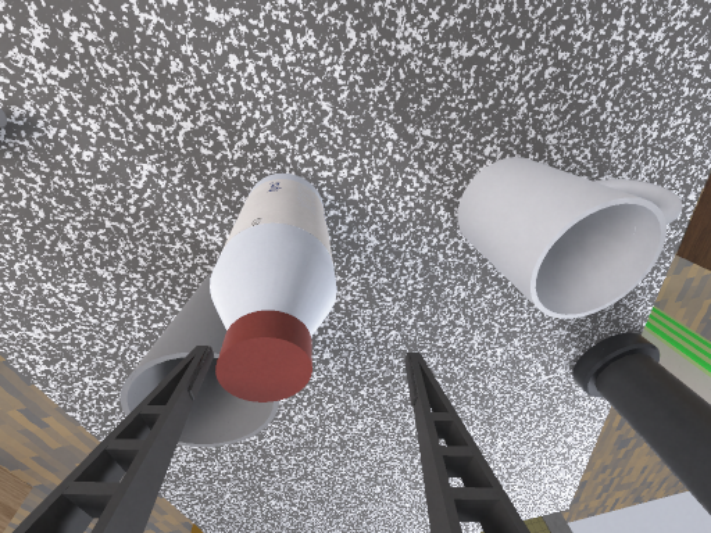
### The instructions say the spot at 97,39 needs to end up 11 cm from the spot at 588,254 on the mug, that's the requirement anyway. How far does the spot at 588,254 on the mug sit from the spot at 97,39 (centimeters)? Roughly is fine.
31

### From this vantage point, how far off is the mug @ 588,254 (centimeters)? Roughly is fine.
21

